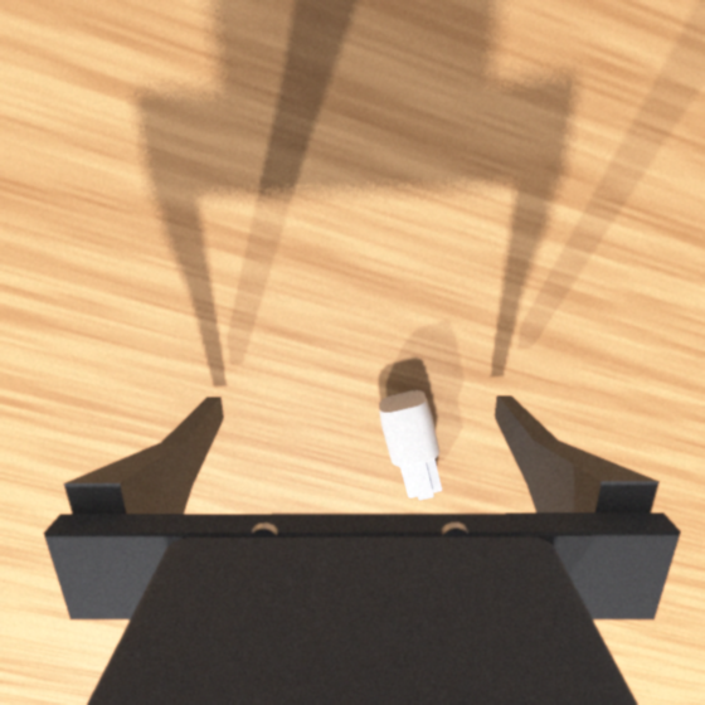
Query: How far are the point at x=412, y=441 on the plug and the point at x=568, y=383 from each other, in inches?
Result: 2.3 in
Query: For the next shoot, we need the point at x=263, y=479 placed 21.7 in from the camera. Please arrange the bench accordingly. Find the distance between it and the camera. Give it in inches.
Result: 6.7 in
